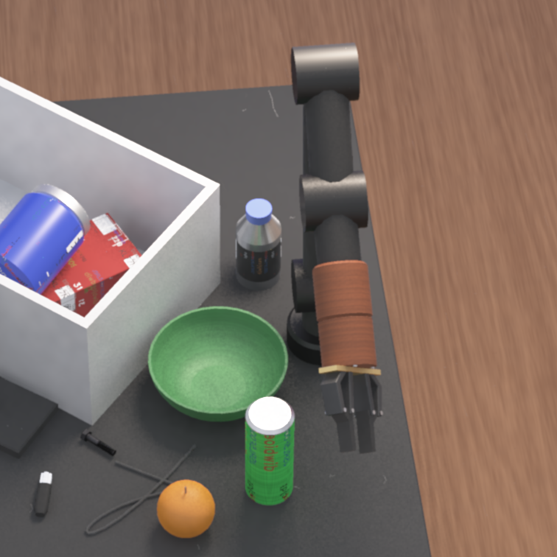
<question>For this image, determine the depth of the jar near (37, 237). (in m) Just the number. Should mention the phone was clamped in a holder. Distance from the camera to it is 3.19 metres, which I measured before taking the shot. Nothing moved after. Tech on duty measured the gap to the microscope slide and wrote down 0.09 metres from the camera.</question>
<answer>3.19</answer>
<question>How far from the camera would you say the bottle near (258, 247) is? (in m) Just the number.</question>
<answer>3.28</answer>
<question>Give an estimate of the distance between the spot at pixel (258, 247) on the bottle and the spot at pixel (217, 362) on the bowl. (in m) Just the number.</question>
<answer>0.14</answer>
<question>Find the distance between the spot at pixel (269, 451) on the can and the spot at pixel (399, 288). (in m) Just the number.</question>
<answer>1.17</answer>
